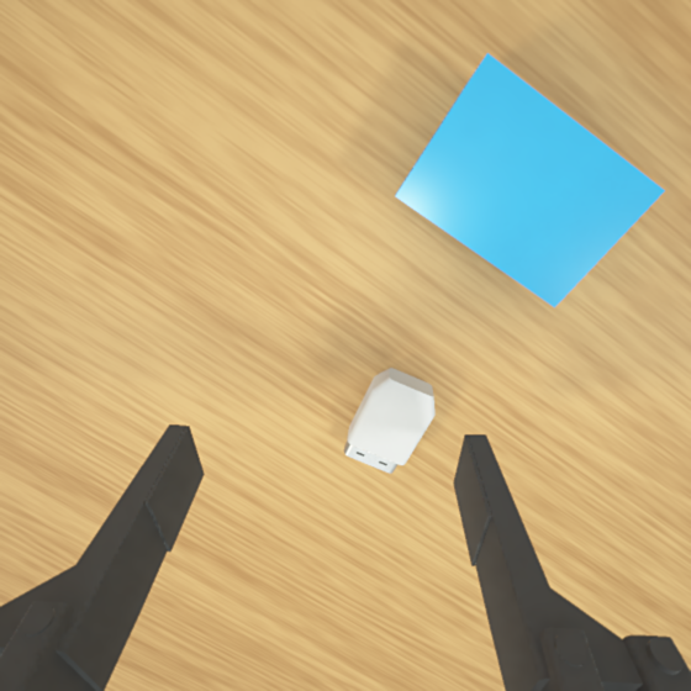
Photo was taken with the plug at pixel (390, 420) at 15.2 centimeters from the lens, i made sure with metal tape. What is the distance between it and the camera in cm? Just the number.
15.2
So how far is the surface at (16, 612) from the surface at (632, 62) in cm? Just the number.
20.7
